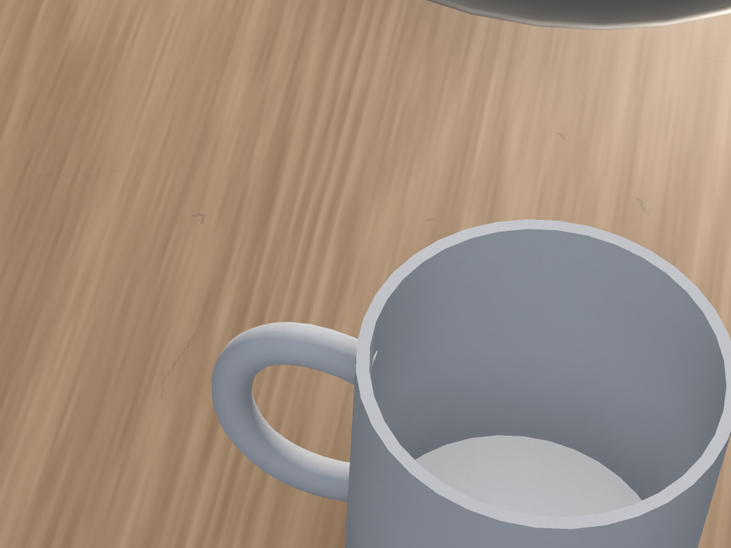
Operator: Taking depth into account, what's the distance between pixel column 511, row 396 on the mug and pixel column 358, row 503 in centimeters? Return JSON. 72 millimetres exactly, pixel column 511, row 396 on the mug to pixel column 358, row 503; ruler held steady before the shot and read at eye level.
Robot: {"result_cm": 7.2}
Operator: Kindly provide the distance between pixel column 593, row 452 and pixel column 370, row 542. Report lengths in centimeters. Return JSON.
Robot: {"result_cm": 8.8}
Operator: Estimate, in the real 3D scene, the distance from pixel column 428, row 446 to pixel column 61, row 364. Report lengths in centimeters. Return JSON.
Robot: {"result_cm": 10.2}
